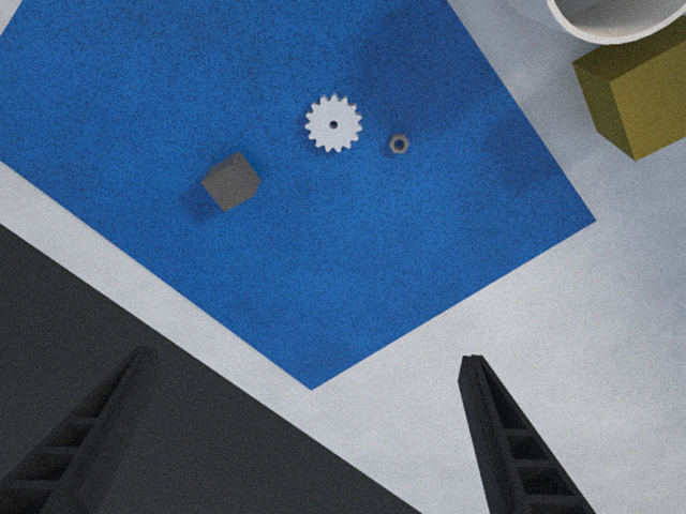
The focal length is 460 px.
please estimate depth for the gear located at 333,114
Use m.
0.327 meters

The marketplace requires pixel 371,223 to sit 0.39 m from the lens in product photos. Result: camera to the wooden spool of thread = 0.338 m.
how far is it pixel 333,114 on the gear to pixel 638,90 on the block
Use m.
0.188 meters

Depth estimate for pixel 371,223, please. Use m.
0.385 meters

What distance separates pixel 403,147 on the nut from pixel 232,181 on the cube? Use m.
0.129 meters

